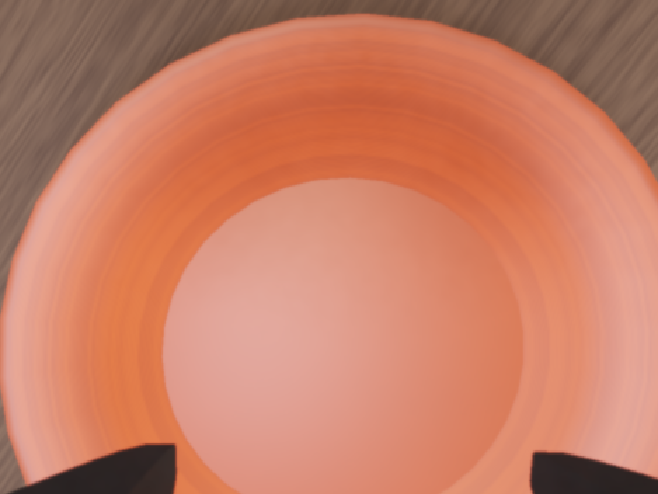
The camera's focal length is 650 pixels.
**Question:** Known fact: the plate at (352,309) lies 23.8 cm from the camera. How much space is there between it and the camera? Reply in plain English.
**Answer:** The camera sees the plate at (352,309) at a depth of 23.8 cm.

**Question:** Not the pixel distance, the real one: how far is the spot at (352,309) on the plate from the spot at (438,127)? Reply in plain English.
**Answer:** Measured point to point, the spot at (352,309) on the plate and the spot at (438,127) are 7.1 cm apart.

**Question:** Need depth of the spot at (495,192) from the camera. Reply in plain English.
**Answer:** The spot at (495,192) sits 22.9 cm from the camera.

